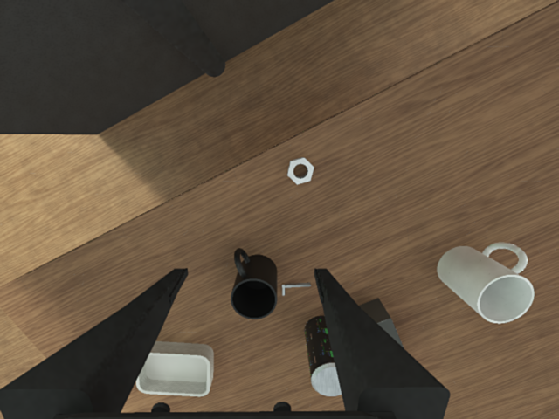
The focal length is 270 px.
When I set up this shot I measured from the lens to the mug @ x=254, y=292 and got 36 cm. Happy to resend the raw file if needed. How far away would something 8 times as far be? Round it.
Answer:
288 cm
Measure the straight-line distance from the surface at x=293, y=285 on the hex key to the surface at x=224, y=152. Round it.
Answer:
53 cm
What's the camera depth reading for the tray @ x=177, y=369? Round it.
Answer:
41 cm
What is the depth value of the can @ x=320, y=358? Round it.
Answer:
31 cm
